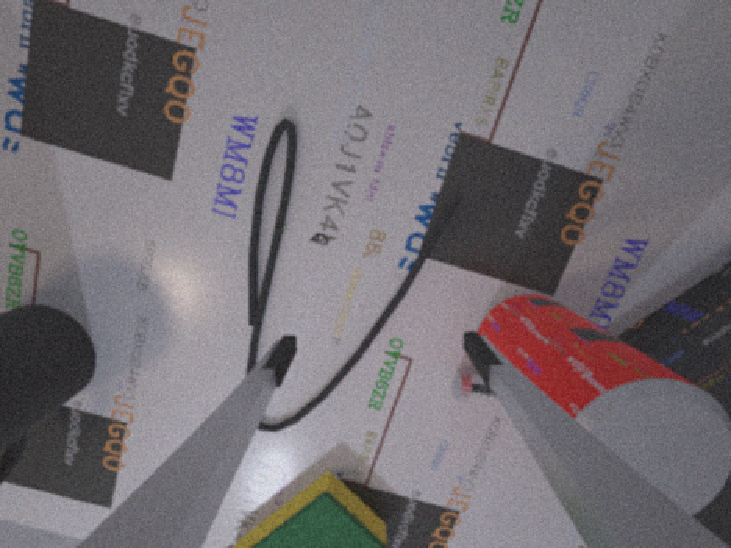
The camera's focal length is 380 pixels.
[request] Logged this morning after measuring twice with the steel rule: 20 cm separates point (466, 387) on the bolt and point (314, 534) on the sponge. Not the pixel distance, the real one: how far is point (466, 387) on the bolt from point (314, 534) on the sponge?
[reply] Straight line: 20 cm.
